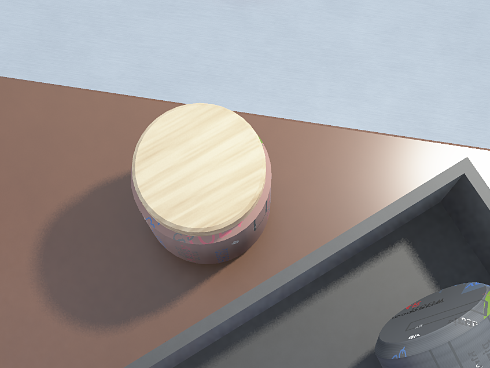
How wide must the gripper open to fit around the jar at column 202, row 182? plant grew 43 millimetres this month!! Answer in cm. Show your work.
Distance ≈ 49.8 cm
Edges: (131, 181), (271, 186)
Size in the image = √((271 - 131)² + (186 - 181)²) = 140 px
Focal length ≈ 900 px
Actual size = distance × size in the image / focal length = 49.8 × 140 / 900 = 7.7 cm
